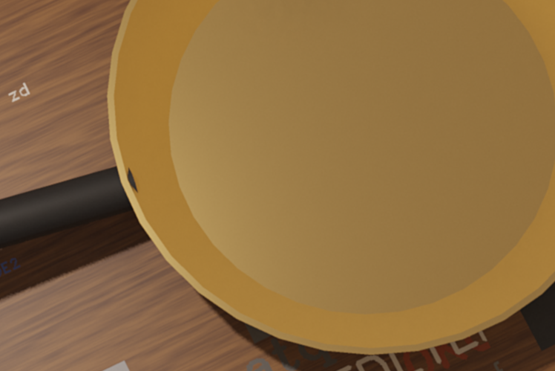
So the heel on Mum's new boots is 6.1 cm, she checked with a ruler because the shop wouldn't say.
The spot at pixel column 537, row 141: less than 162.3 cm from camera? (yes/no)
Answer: Yes
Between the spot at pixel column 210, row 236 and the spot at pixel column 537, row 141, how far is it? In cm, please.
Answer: 16.3 cm
